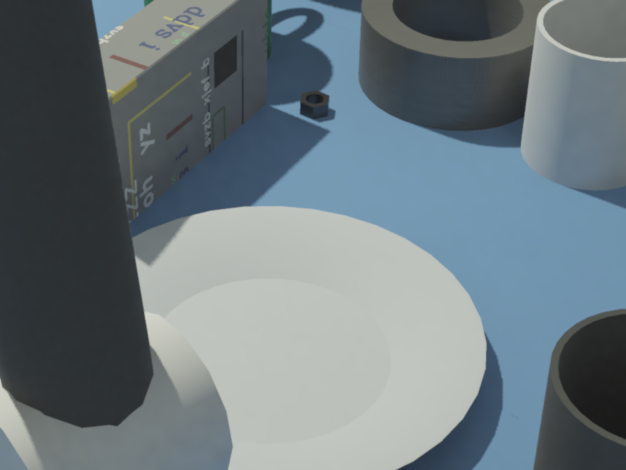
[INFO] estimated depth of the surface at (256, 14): 84.6 centimetres
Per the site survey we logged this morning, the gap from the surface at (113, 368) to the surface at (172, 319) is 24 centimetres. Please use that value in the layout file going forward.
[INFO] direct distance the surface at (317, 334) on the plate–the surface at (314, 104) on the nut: 20.2 centimetres
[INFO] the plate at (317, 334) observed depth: 76.6 centimetres
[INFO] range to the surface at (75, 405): 53.3 centimetres
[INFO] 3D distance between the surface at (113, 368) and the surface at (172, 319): 24 centimetres
